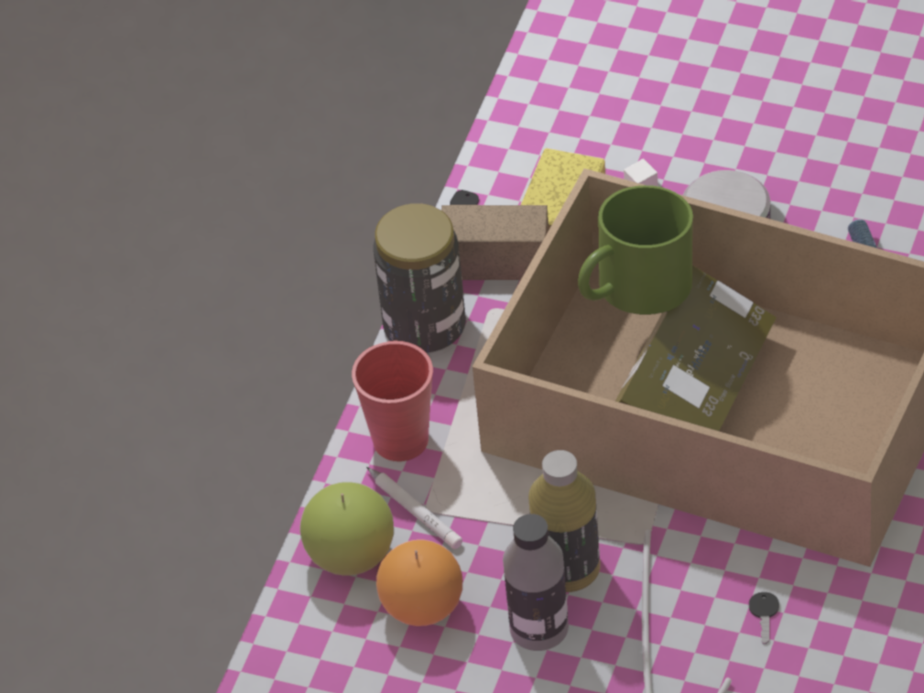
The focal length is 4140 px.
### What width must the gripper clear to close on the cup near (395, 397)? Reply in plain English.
Something like 0.2 ft.

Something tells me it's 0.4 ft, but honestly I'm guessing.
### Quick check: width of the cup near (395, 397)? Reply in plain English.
Roughly 0.2 ft.

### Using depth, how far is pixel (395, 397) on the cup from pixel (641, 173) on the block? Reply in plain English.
About 1.2 ft apart.

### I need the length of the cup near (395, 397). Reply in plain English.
That's around 0.4 ft.

